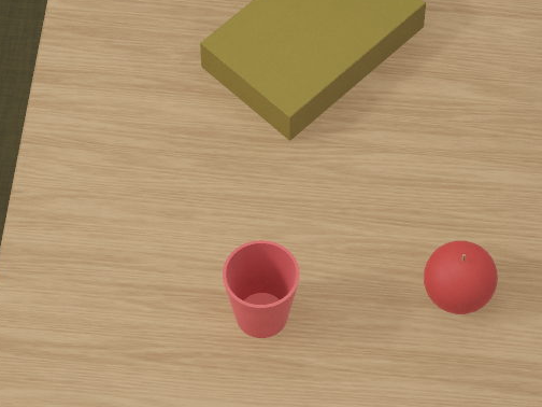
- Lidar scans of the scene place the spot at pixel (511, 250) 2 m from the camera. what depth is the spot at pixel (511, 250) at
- The distance from the camera to the spot at pixel (511, 250) is 2 m.
